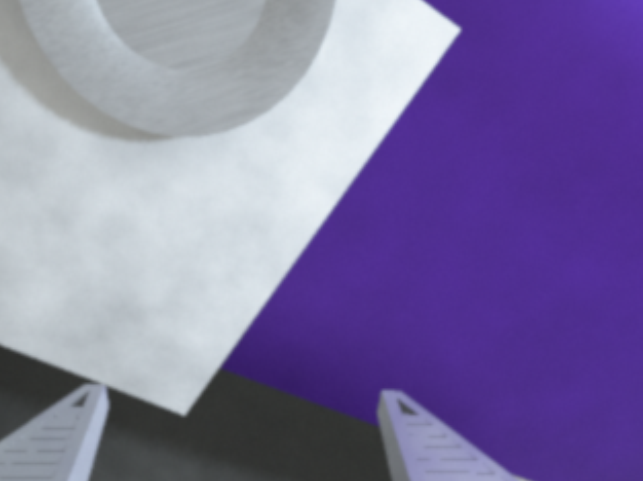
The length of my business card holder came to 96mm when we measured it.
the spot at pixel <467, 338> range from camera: 438mm
